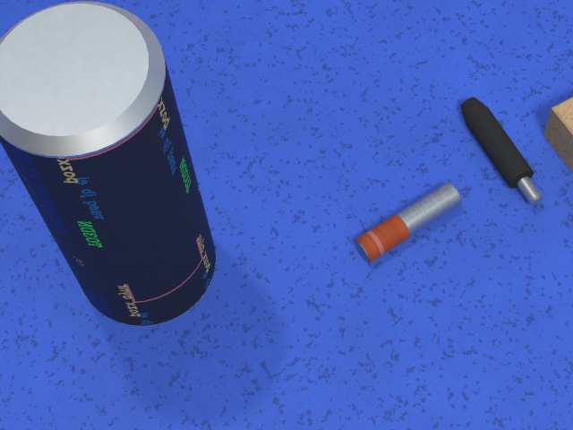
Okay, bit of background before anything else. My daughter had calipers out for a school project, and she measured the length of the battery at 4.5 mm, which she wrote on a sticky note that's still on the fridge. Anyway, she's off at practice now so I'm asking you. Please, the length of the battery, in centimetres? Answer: 4.5 mm can't be right. It looks like about 4.5 centimeters.
